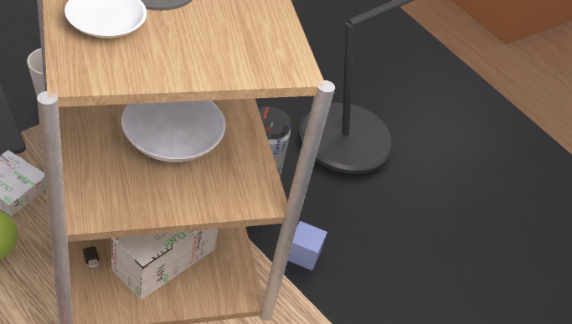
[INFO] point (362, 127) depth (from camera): 130.3 cm
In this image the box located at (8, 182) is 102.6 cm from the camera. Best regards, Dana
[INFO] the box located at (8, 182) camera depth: 102.6 cm
